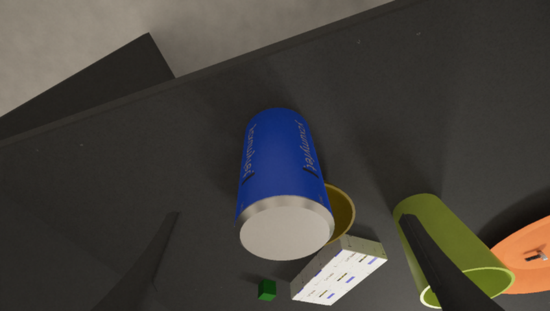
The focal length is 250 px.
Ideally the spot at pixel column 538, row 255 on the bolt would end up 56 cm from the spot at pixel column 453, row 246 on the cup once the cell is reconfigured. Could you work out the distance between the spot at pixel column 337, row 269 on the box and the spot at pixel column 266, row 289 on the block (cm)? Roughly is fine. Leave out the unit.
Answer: 13
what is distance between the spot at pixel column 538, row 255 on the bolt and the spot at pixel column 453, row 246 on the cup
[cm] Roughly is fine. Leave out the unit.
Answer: 29
